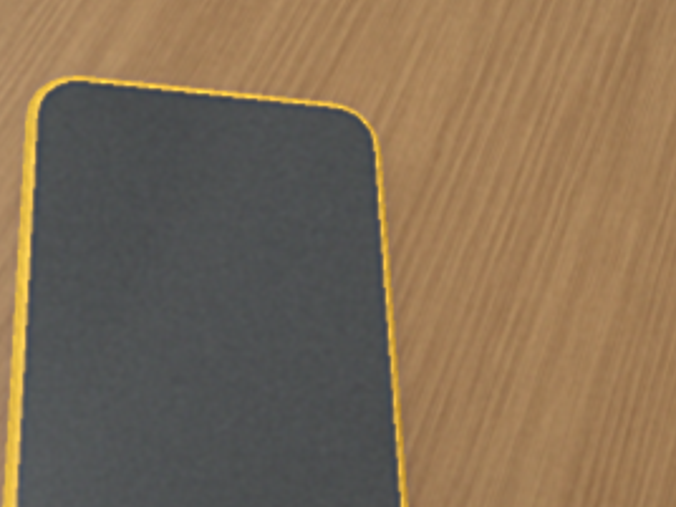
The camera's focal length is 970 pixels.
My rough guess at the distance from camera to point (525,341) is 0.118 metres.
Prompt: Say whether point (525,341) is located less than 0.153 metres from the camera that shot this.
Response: no

